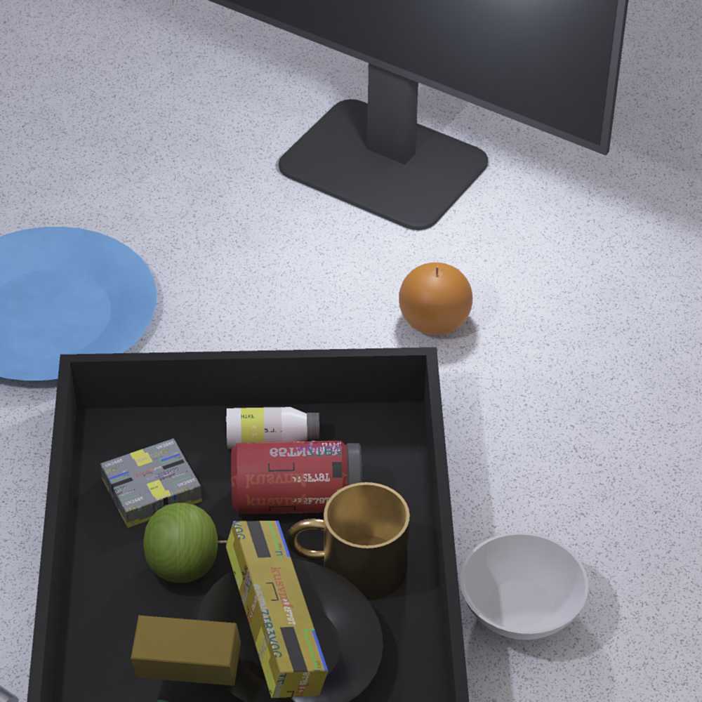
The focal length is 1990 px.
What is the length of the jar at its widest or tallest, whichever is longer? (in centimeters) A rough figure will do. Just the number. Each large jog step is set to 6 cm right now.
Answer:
13
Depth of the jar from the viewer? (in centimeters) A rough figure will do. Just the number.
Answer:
200
